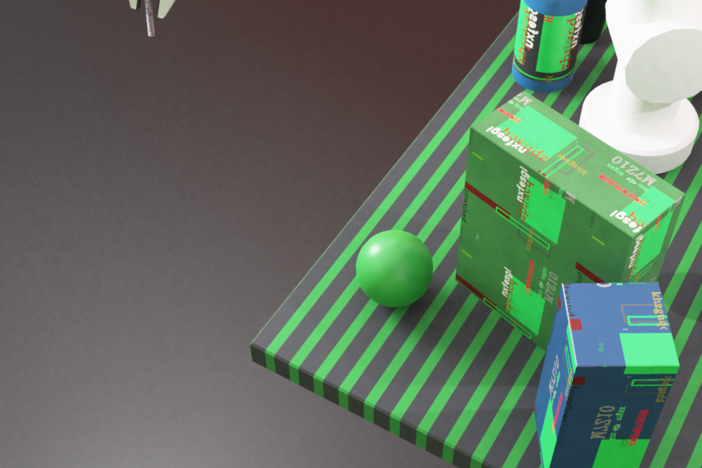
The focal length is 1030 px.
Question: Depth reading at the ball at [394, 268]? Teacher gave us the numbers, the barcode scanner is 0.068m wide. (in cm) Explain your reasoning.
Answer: True size ≈ 6.8 cm
Edges: (356, 268), (432, 268)
Size in the image = 432 - 356 = 76 px
Depth = focal length * true size / size in the image = 1030 * 6.8 / 76 = 92.2 cm
